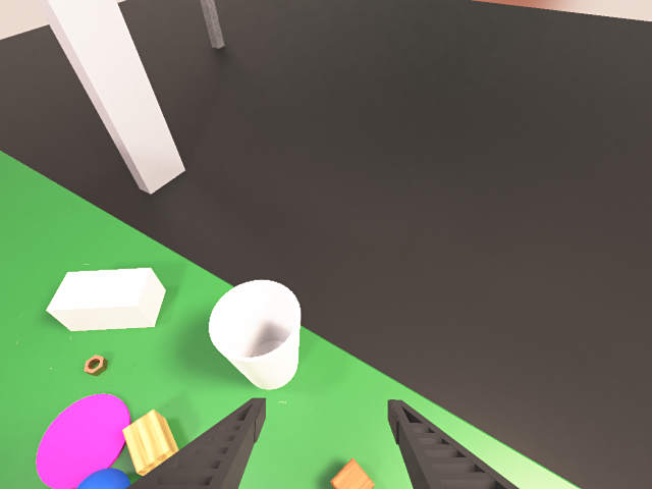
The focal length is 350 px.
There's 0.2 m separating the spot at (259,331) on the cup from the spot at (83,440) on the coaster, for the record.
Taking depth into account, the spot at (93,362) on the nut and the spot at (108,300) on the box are 0.073 m apart.
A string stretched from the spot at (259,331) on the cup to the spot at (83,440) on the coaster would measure 0.2 m.
